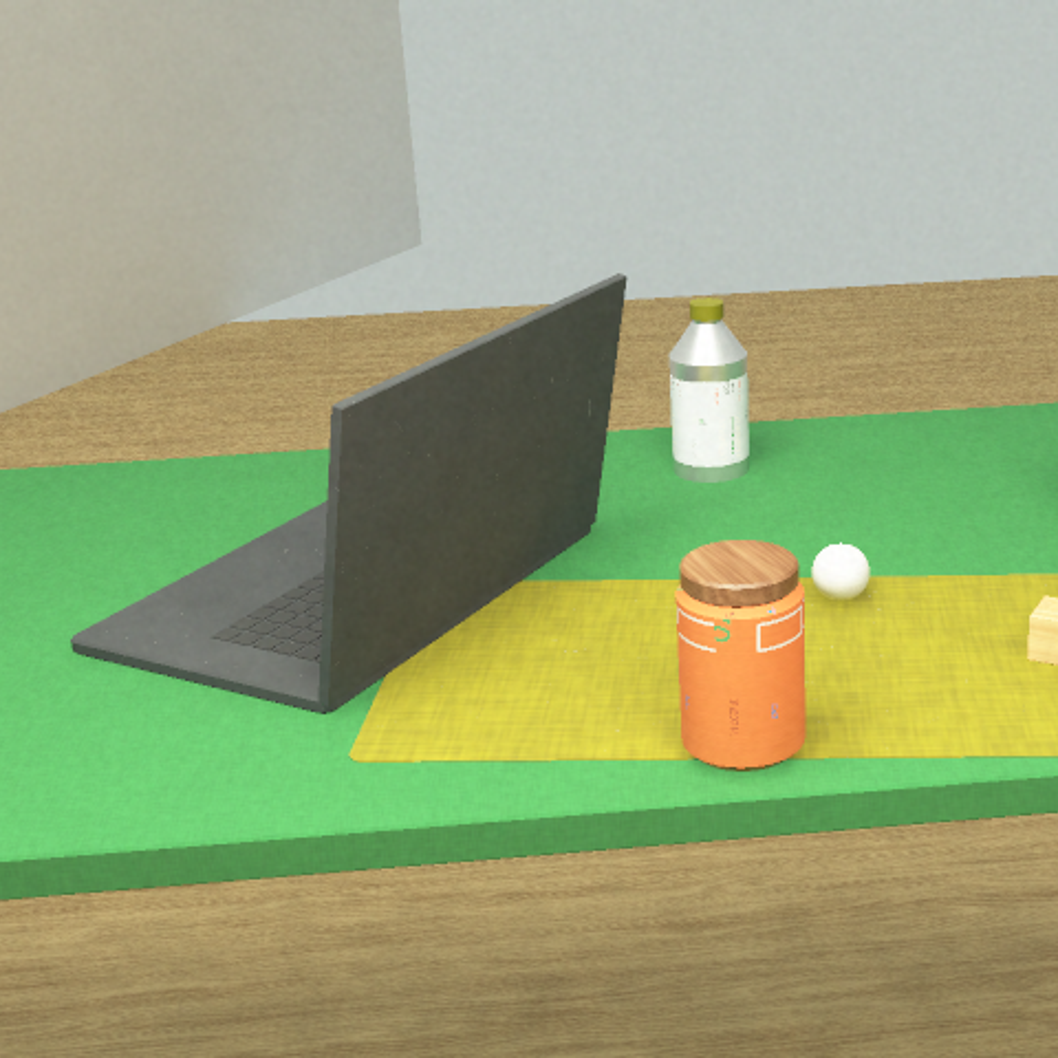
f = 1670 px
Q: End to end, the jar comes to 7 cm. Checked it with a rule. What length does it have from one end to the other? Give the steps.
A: Physical size = 7.0 cm, as given
No estimate is needed, so the answer is 7.0 cm.
